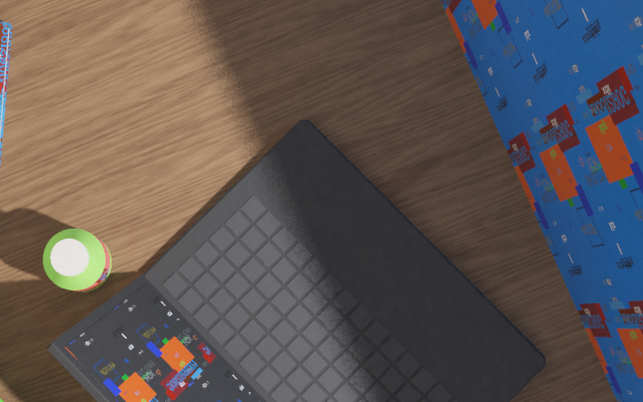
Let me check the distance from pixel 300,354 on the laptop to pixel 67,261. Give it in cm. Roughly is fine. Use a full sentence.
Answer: The distance from pixel 300,354 on the laptop to pixel 67,261 is 23 centimetres.
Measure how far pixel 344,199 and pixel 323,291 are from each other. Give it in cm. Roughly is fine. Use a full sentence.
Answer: The distance from pixel 344,199 to pixel 323,291 is 8 centimetres.
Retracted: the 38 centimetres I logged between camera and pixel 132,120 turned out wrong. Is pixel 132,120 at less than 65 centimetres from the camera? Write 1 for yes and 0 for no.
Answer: 0
